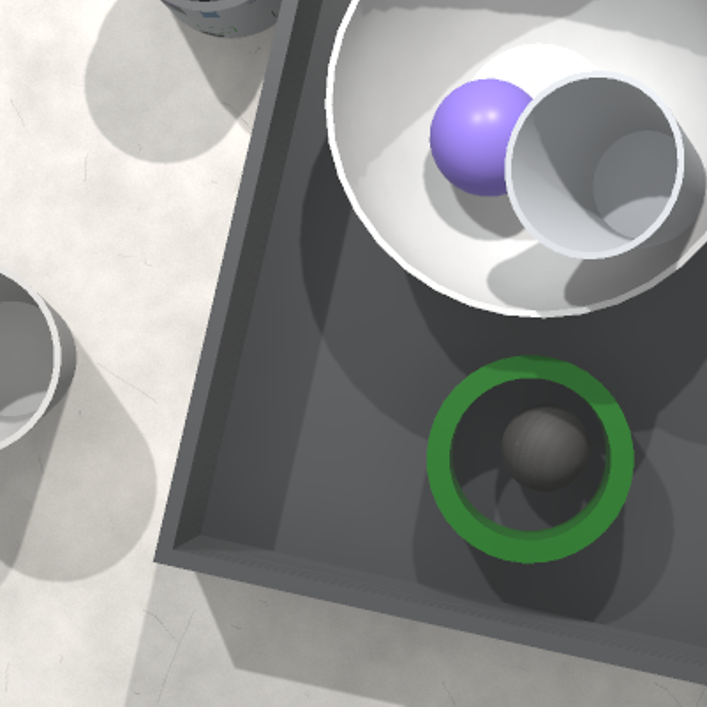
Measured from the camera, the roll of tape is 836 mm away.
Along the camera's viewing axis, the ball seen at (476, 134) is 831 mm out.
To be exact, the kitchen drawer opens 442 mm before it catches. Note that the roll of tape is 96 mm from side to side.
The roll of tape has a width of 96 mm.
